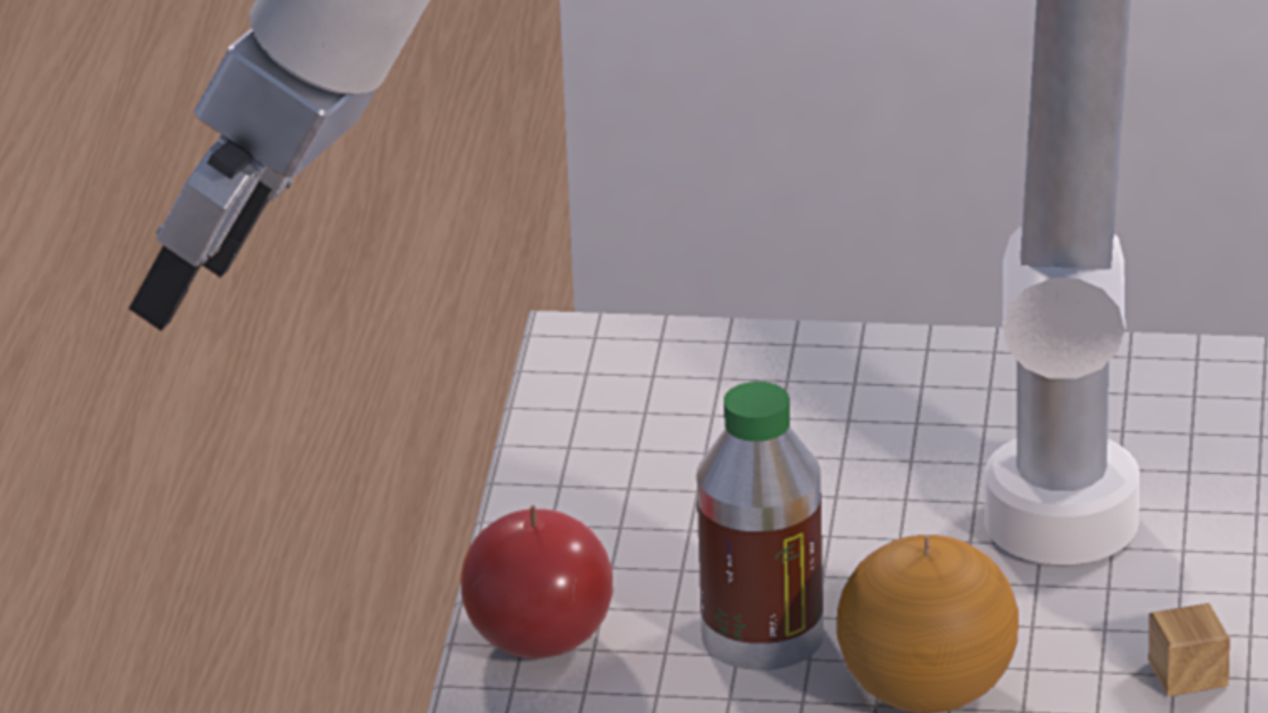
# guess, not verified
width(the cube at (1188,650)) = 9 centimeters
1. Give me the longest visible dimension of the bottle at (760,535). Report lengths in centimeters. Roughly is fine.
I make the bottle at (760,535) about 14 centimeters.
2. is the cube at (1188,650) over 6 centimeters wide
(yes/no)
No.
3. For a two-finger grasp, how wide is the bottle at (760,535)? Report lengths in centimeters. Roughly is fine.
Around 6 centimeters, I'd say.
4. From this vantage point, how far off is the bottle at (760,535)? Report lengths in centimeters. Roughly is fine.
Depth: 256 centimeters.
